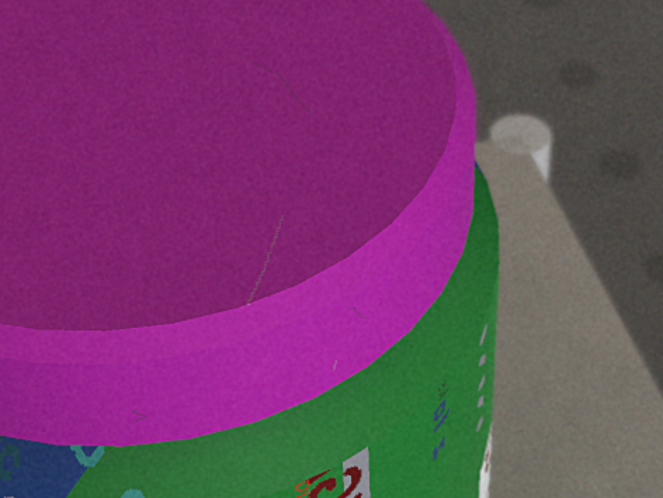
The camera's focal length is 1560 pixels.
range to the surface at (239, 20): 16.5 cm
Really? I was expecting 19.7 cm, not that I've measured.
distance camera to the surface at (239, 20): 16.5 cm
